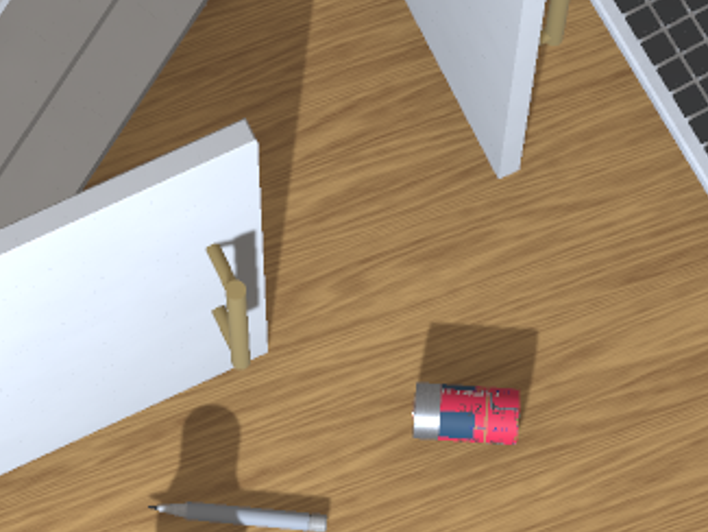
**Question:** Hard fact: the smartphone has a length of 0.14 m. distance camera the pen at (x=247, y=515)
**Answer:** about 2.25 m

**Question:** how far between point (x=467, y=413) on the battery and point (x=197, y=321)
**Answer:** about 0.19 m

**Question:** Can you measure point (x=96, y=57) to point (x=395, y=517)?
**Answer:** about 0.34 m

